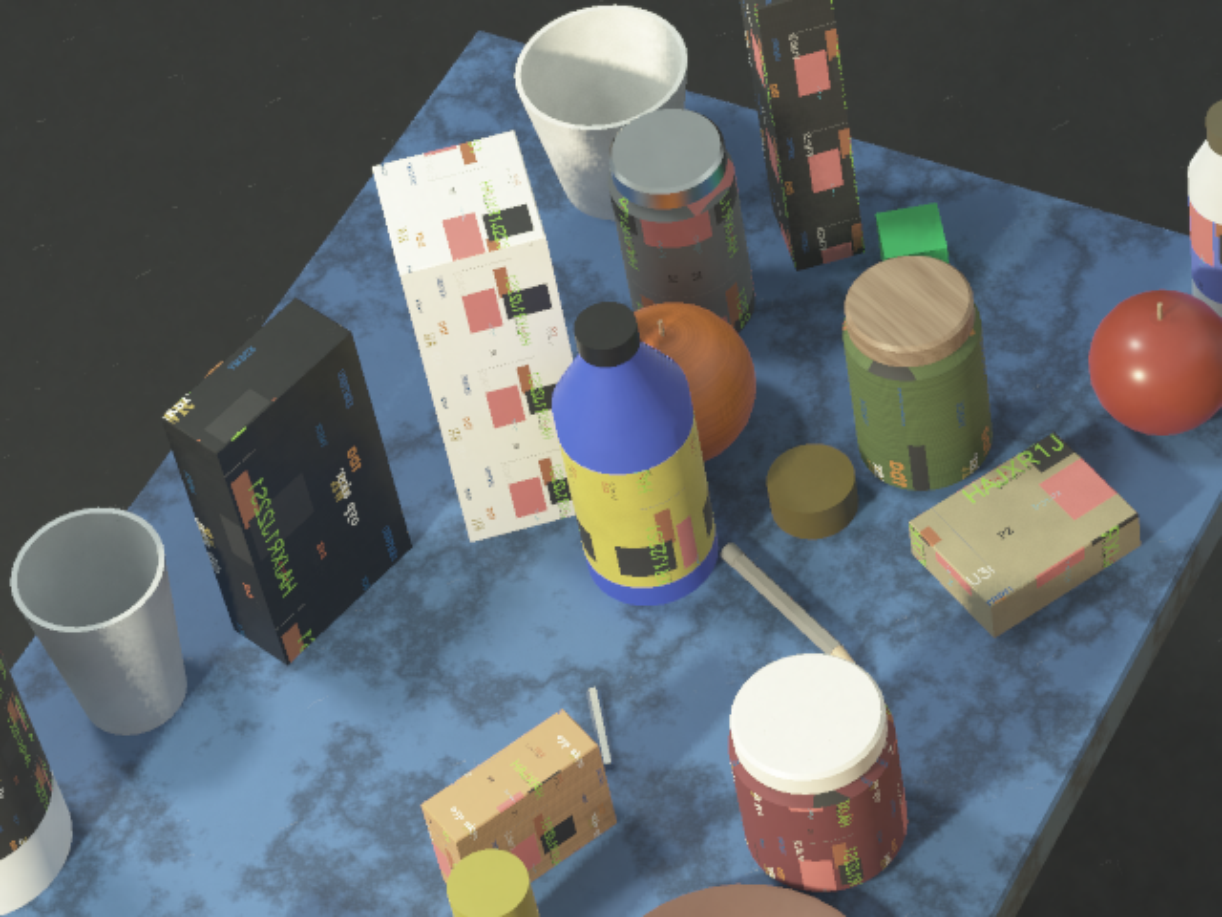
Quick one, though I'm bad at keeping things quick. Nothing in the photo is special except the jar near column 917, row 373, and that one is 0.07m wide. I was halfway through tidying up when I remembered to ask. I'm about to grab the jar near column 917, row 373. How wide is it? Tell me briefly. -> 0.07m
